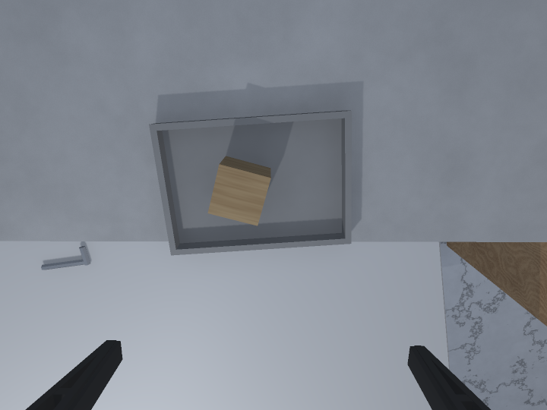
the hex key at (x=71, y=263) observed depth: 0.358 m
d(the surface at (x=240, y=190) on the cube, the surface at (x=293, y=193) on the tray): 0.069 m
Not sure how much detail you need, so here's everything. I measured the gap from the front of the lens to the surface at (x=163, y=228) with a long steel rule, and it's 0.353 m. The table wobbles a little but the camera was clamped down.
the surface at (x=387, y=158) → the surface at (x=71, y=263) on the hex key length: 0.346 m
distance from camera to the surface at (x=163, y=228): 0.353 m
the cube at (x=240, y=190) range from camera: 0.292 m
